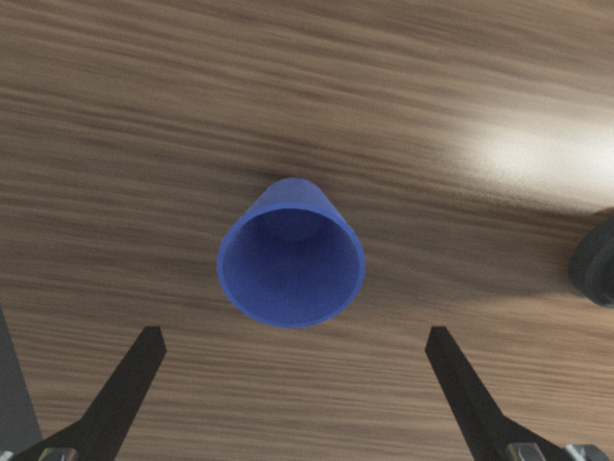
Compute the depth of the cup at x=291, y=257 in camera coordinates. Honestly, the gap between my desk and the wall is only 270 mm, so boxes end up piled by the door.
221 mm
